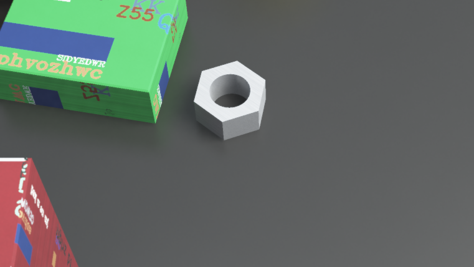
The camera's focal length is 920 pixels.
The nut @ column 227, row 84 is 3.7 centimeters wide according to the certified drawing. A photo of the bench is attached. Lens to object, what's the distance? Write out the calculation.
Actual span ~ 3.7 cm (as stated)
Edges: (196, 93), (263, 107)
Span in the image = sqrt((263 - 196)**2 + (107 - 93)**2) = 68 px
Depth = focal length * actual span / span in the image = 920 * 3.7 / 68 = 50.1 cm
